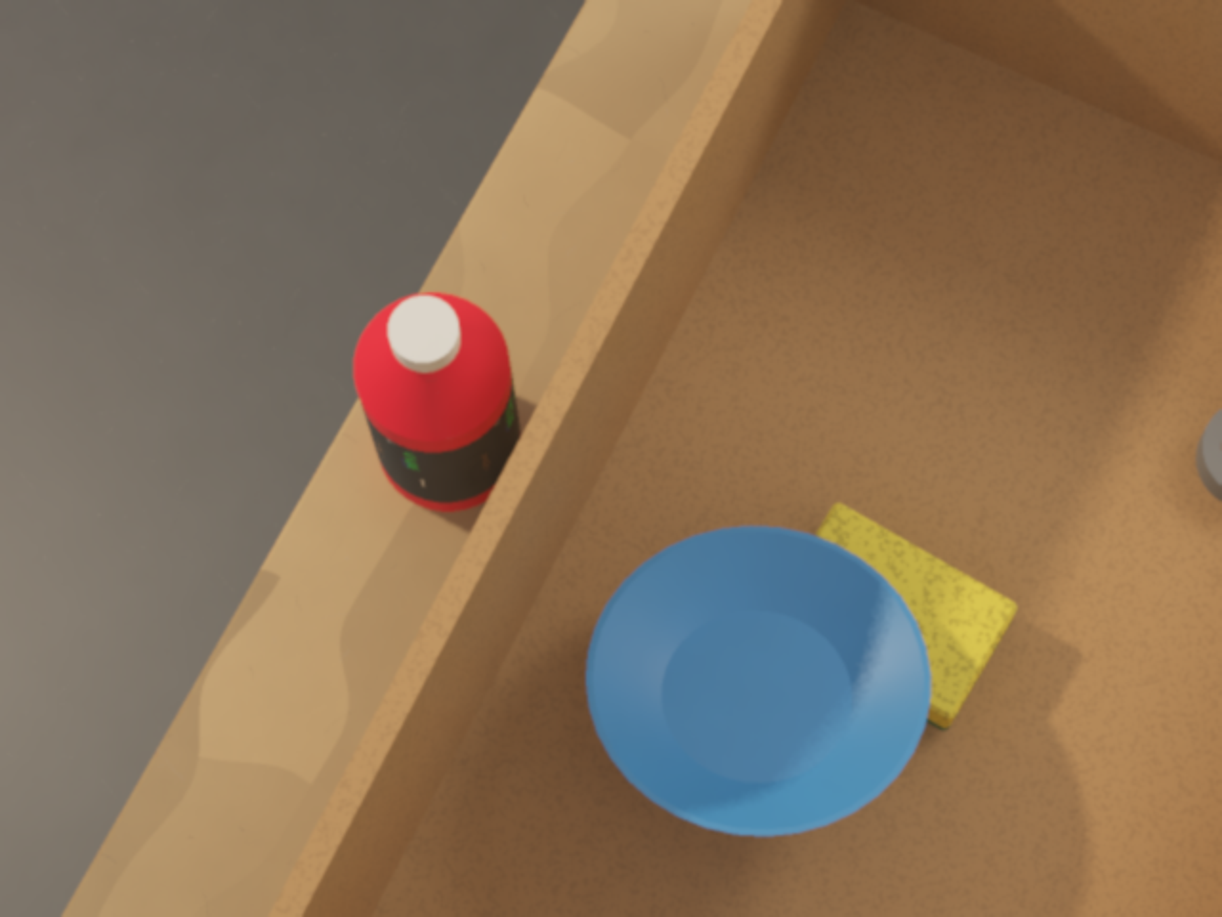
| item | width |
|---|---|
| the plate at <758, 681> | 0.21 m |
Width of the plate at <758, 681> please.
0.21 m.

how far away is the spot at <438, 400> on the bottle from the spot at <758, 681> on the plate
Approx. 0.27 m.

